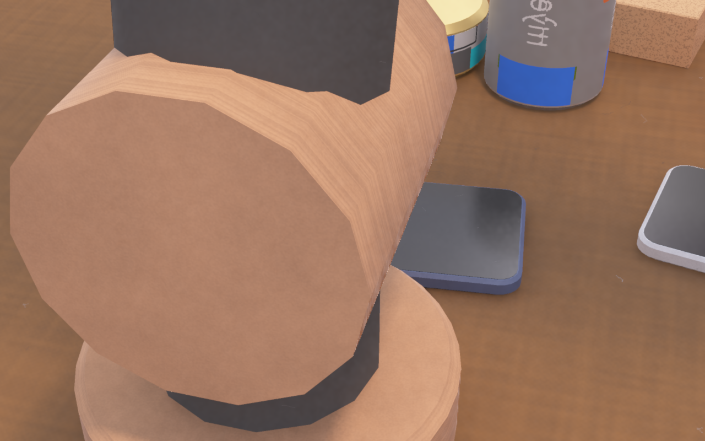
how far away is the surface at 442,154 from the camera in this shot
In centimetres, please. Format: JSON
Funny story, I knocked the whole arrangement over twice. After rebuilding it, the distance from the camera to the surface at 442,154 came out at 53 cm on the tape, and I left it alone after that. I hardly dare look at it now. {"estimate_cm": 53}
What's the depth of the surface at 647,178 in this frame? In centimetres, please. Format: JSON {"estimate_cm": 51.2}
